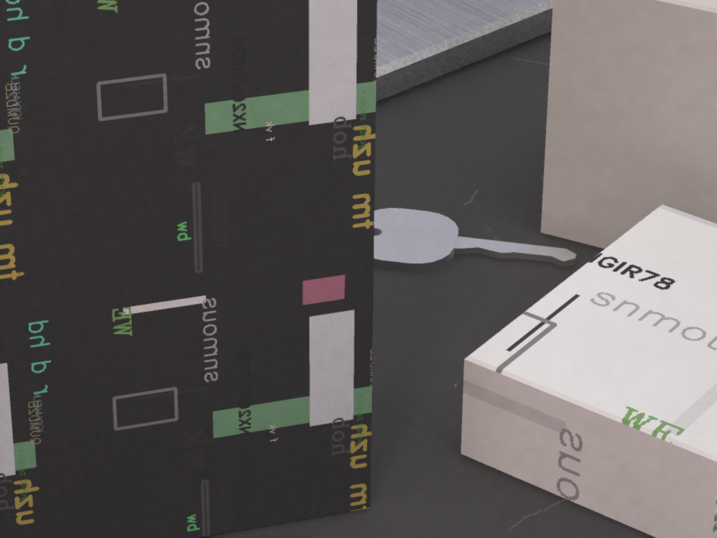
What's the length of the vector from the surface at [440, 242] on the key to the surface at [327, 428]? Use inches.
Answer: Approx. 4.9 inches
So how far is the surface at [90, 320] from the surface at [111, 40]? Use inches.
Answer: Approx. 2.6 inches
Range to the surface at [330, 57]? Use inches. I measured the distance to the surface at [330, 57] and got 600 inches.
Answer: That 600 inches doesn't fit this picture. I'd estimate 20.9 inches.
